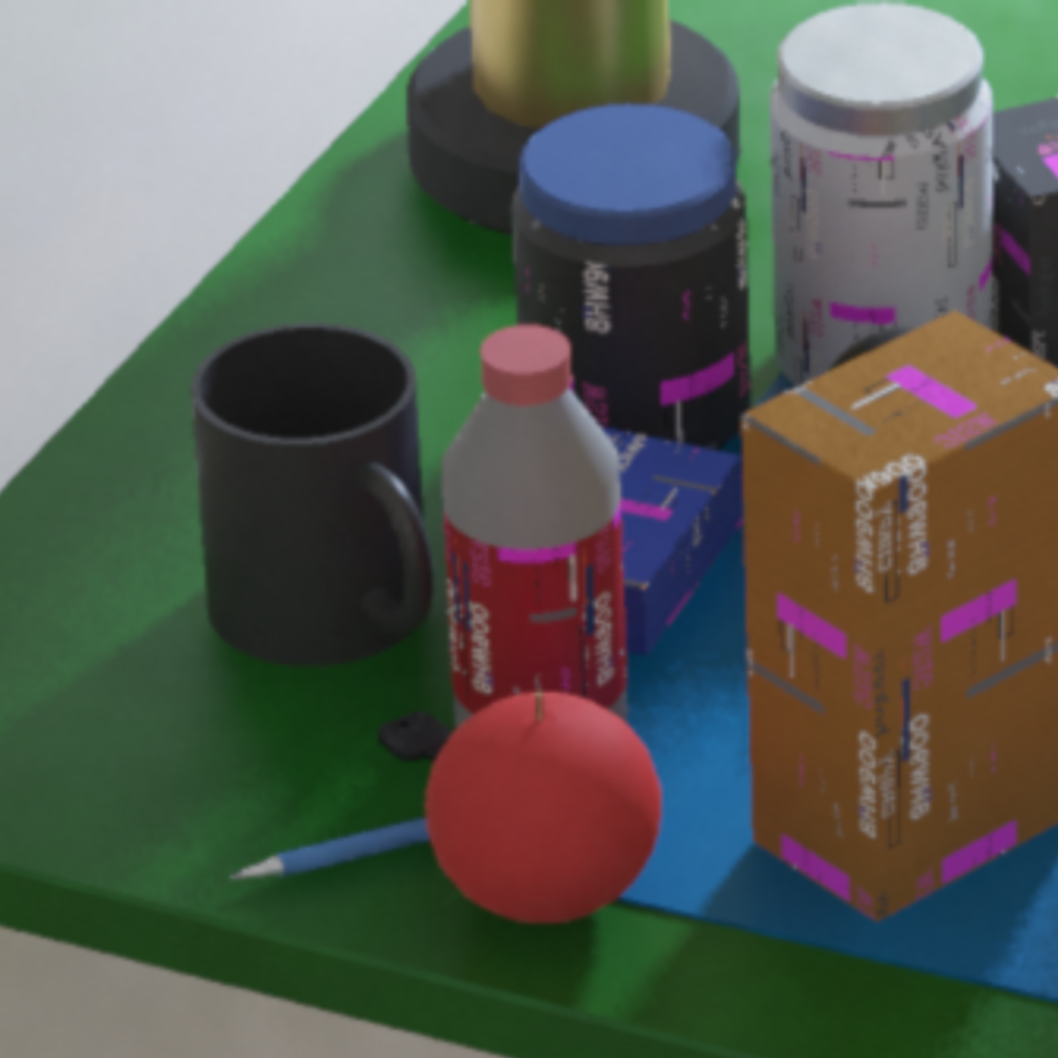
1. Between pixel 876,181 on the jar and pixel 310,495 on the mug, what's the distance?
From pixel 876,181 on the jar to pixel 310,495 on the mug it is 25cm.
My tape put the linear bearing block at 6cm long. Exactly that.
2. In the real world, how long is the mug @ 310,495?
The span of the mug @ 310,495 along its longest direction is 12cm.
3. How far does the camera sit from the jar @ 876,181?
Relative to the camera, the jar @ 876,181 sits at a depth of 277cm.
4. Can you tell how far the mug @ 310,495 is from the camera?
The mug @ 310,495 is at a depth of 266cm.
